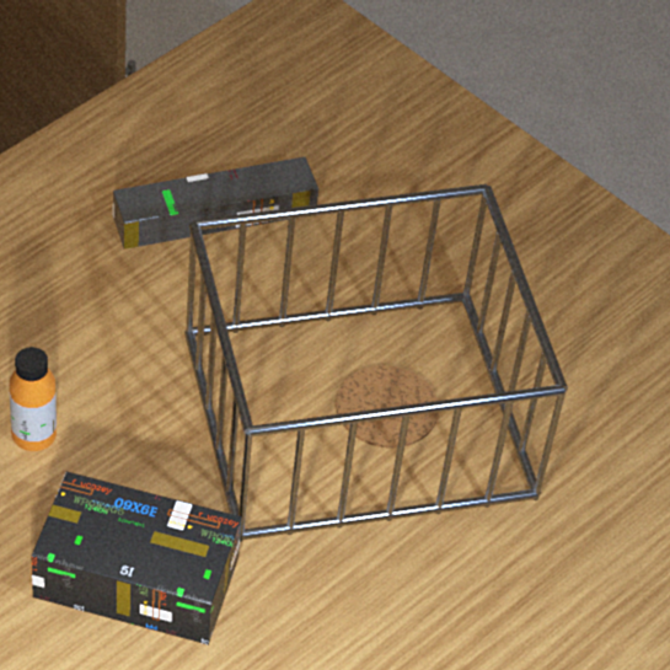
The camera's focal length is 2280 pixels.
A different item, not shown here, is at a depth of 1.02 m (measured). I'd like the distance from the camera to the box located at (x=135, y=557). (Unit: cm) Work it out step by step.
Physical size ~ 16.9 cm
Opposite edges: (41, 531), (229, 582)
Size in pixels = sqrt((229 - 41)**2 + (582 - 531)**2) = 195 px
Depth = focal length * physical size / size in pixels = 2280 * 16.9 / 195 = 197.6 cm
